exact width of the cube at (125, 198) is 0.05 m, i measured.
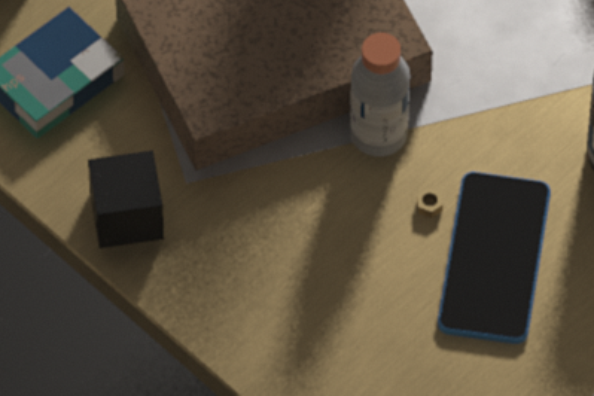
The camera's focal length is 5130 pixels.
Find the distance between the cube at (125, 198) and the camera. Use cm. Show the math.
Physical size ~ 5.0 cm (as stated)
Edge pixels: (92, 204), (160, 194)
Apparent size = sqrt((160 - 92)**2 + (204 - 194)**2) = 69 px
Depth = focal length * physical size / apparent size = 5130 * 5.0 / 69 = 371.7 cm
